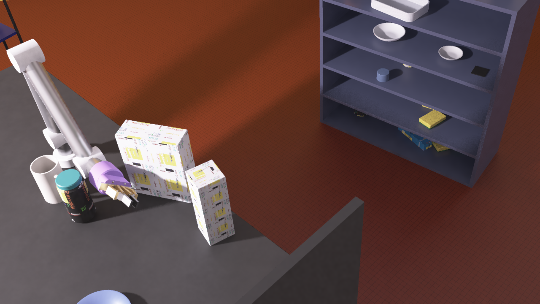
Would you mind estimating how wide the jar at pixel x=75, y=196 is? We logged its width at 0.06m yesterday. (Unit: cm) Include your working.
Actual span = 6.0 cm (as stated)
So the width is 6.0 cm.
